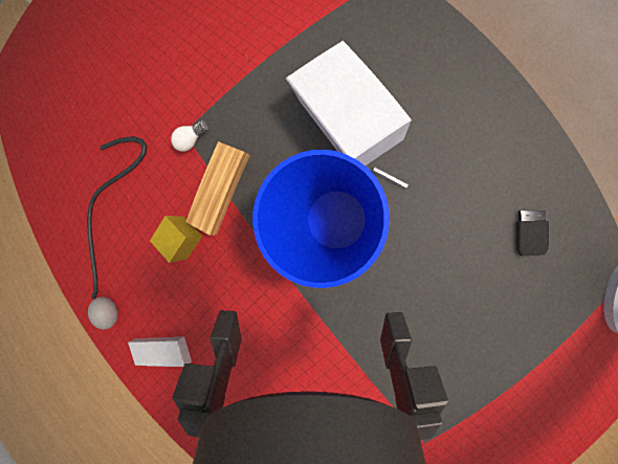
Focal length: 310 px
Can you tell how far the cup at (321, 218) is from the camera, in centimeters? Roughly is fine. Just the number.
27
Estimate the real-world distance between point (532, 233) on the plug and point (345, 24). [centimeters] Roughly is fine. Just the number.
27
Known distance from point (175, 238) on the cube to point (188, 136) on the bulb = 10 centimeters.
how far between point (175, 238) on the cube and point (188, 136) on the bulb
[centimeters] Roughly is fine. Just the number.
10
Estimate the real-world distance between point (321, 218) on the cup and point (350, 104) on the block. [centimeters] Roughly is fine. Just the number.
10
